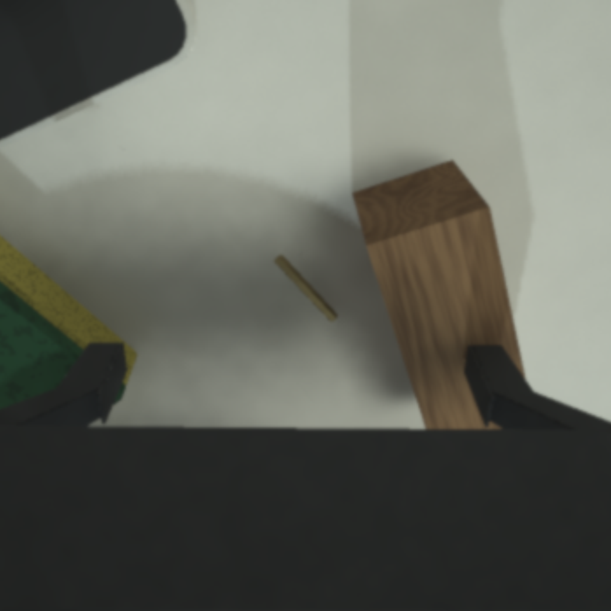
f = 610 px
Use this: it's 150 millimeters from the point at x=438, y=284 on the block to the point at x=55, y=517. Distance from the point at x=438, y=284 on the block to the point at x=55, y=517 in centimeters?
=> 15 centimeters
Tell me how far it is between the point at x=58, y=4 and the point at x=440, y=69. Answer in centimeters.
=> ~14.3 centimeters
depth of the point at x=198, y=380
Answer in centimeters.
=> ~31.1 centimeters
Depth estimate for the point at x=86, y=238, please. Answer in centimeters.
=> ~26.7 centimeters
